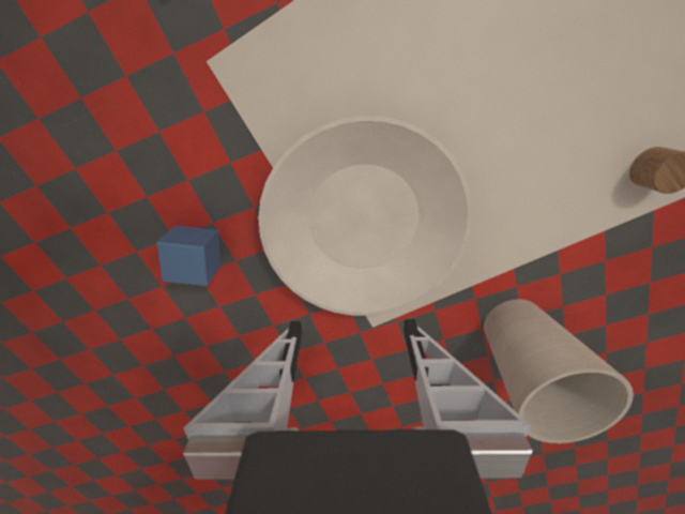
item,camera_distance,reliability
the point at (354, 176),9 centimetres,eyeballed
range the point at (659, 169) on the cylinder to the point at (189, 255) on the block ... 33 centimetres
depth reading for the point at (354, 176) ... 24 centimetres
